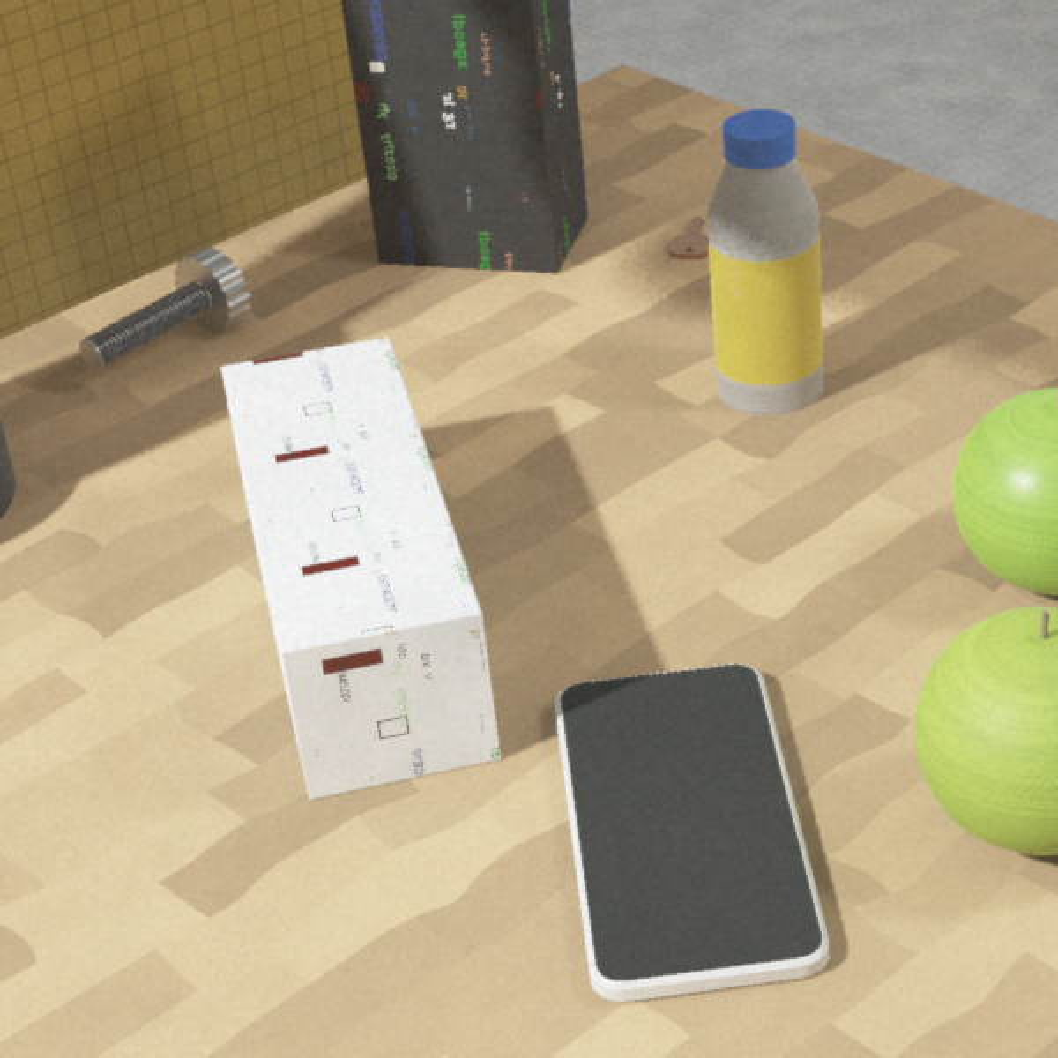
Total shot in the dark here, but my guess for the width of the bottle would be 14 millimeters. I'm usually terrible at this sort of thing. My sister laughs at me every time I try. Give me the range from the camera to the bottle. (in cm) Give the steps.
Real size ≈ 4.6 cm
Opposite edges: (709, 264), (818, 260)
Size in pixels = √((818 − 709)² + (264 − 260)²) = 109 px
Focal length ≈ 2400 px
Depth = focal length × real size / size in pixels = 2400 × 4.6 / 109 = 101.3 cm
